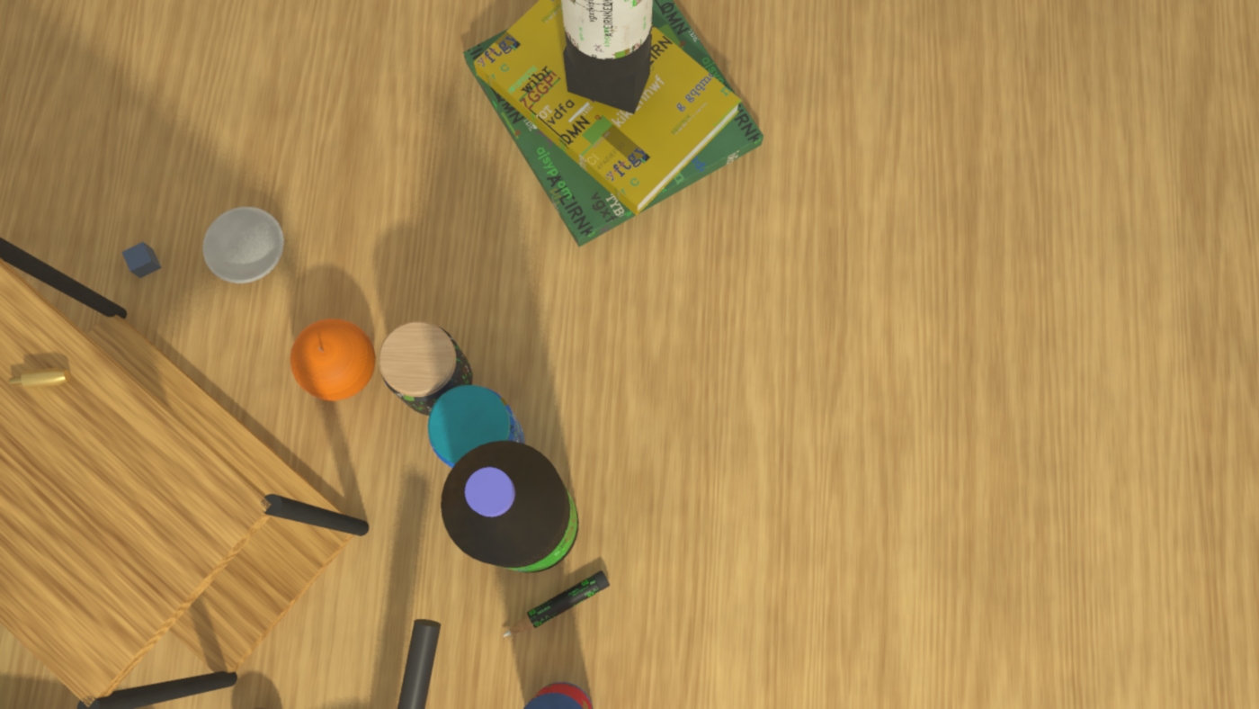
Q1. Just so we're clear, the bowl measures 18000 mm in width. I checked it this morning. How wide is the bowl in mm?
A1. 18000 mm can't be right. It looks like about 77 mm.

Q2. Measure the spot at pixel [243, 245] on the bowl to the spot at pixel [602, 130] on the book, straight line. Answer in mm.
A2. About 369 mm

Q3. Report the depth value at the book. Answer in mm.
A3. About 1005 mm

